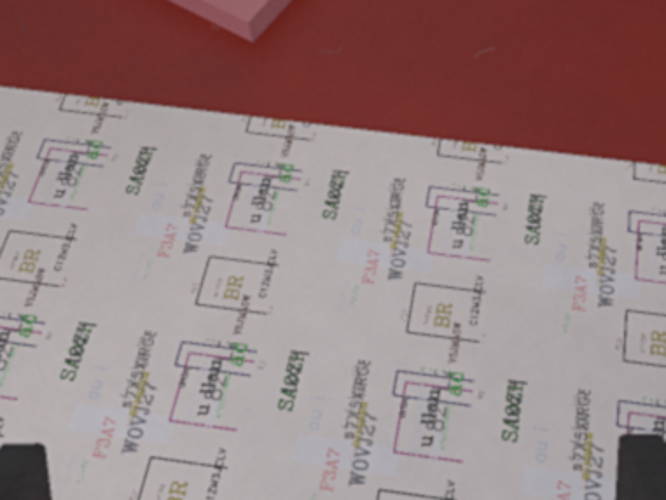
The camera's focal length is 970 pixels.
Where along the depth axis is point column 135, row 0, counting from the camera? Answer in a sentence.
The camera is 0.317 metres from point column 135, row 0.
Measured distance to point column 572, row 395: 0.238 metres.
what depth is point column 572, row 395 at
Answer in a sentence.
You said it's 0.238 metres.
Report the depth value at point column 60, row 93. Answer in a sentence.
The depth is 0.3 metres.
